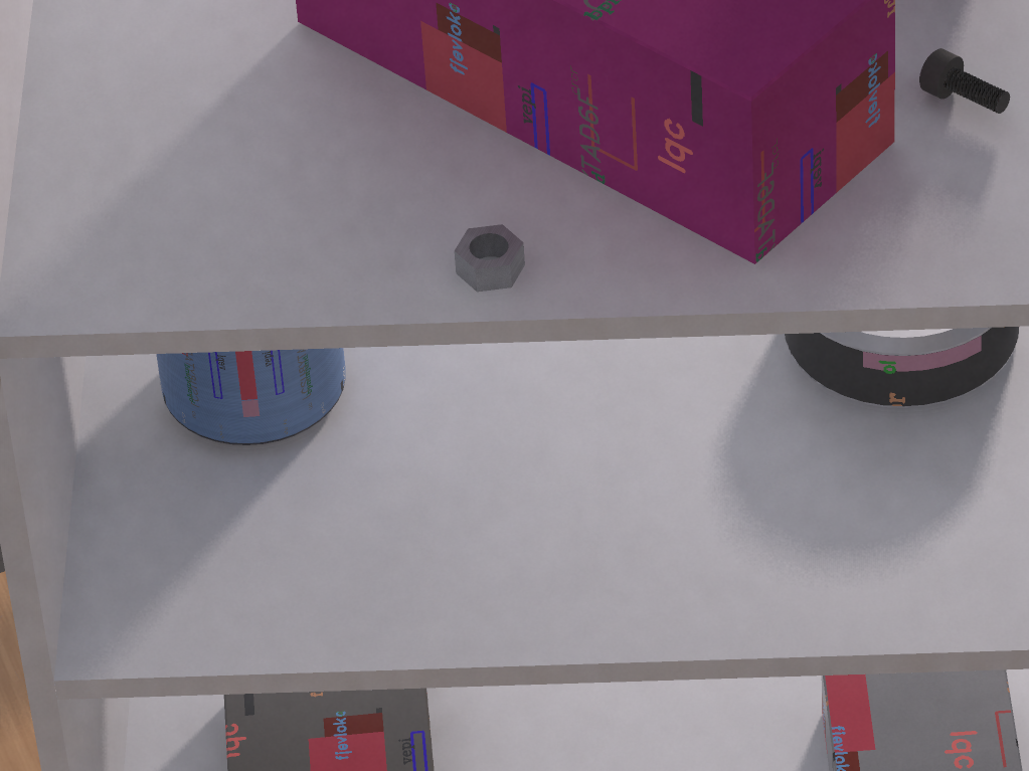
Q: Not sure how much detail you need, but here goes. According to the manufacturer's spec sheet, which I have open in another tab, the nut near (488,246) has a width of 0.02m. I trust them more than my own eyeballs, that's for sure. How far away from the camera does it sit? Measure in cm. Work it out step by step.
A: Physical size ~ 2.0 cm (from the question)
Endpoints: (454, 262), (523, 254)
Apparent size = sqrt((523 - 454)**2 + (262 - 254)**2) = 69 px
Focal length ~ 4900 px
Distance from the camera = focal length * physical size / apparent size = 4900 * 2.0 / 69 = 142.0 cm
